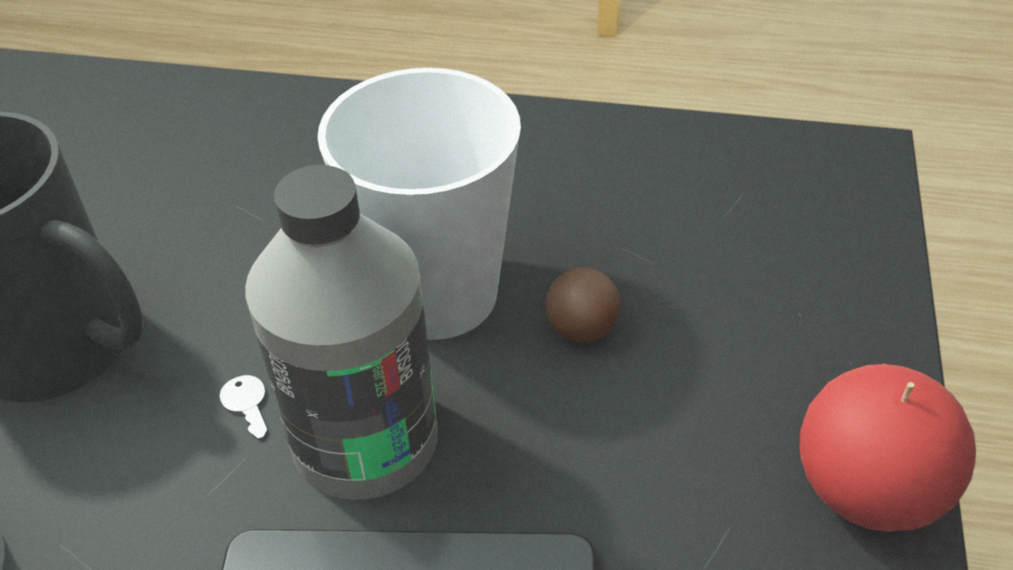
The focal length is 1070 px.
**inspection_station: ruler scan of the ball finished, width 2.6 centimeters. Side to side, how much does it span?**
2.6 centimeters.

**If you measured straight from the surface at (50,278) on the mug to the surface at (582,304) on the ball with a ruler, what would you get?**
17.5 centimeters.

